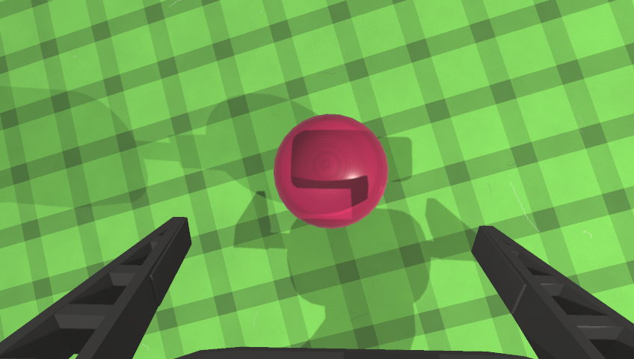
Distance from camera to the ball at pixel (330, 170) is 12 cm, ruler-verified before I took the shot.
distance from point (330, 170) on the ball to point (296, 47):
9 cm
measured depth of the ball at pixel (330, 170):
12 cm
